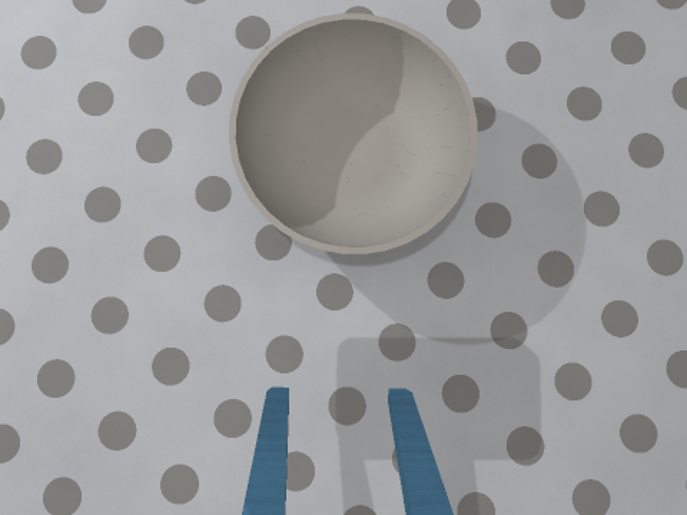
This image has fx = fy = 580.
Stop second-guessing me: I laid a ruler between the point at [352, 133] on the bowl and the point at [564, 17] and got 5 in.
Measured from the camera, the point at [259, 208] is 9.8 in away.
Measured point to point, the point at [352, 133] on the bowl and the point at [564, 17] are 5 in apart.
